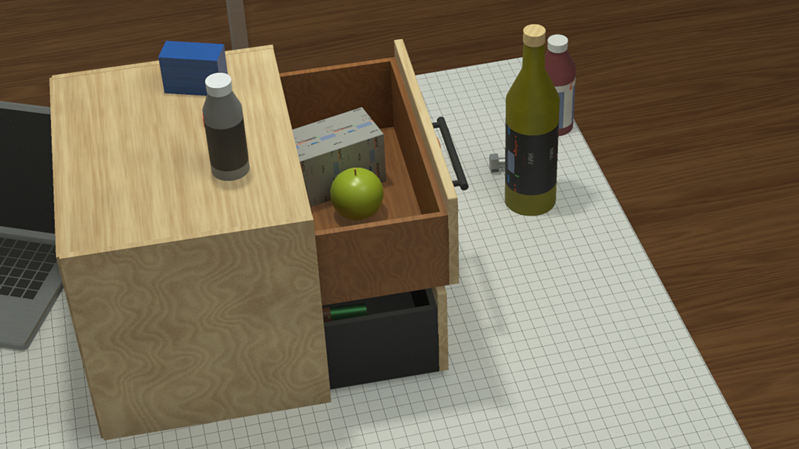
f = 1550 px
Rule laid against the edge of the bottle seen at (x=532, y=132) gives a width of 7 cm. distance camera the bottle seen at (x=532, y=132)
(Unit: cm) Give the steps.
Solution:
Real span ≈ 7.0 cm (given)
Edges: (506, 119), (559, 120)
Apparent span = sqrt((559 - 506)^2 + (120 - 119)^2) = 53 px
Distance from the camera = focal length * real span / apparent span = 1550 * 7.0 / 53 = 204.7 cm
